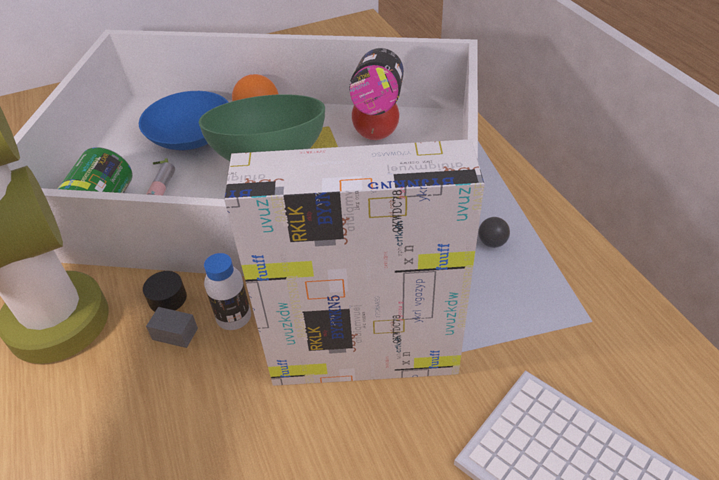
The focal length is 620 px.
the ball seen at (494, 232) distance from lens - 0.78 meters
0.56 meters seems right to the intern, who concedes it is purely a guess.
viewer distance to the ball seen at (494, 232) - 0.78 meters
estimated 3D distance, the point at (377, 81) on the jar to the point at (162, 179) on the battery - 0.34 meters
